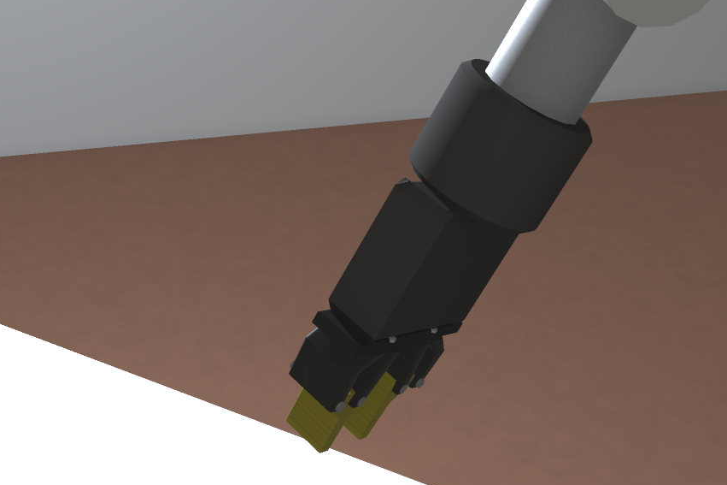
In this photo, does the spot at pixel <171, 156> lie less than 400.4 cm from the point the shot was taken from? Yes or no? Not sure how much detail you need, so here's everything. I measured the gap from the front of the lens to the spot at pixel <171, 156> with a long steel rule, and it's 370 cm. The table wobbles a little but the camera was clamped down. Yes
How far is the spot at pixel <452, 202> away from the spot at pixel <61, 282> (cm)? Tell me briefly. The spot at pixel <452, 202> and the spot at pixel <61, 282> are 267.9 cm apart.
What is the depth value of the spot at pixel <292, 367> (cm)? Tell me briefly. The z-distance from the camera to the spot at pixel <292, 367> is 49.5 cm.
